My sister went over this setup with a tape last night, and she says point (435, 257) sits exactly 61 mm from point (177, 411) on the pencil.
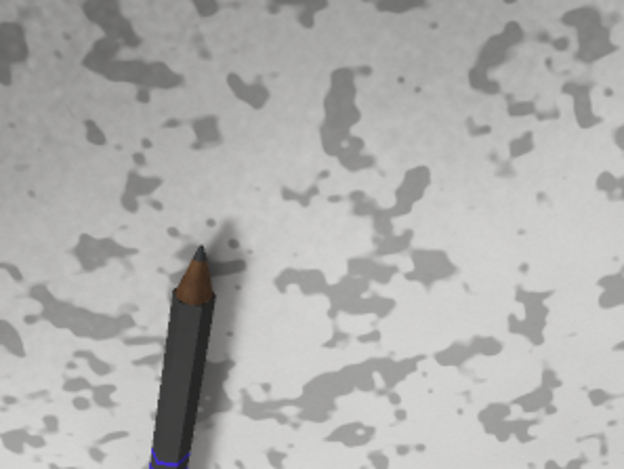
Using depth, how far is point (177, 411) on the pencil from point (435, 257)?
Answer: 61 mm.
